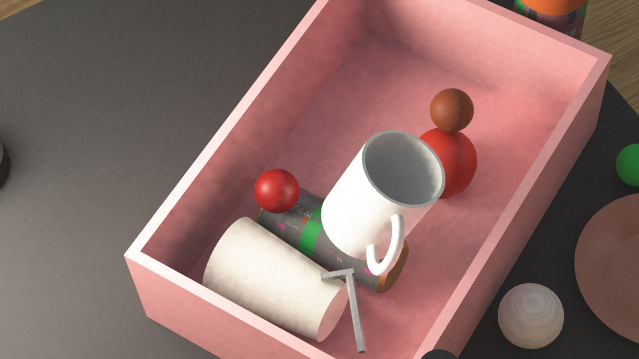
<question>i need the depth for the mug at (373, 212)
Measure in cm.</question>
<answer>110.3 centimetres.</answer>
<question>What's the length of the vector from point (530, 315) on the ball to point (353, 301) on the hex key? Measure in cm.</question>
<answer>15.1 centimetres.</answer>
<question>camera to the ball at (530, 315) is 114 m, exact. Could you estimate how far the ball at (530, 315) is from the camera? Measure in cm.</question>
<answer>That 114 m doesn't fit this picture. I'd estimate 114 centimetres.</answer>
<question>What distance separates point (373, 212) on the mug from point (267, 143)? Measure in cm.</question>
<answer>19.5 centimetres.</answer>
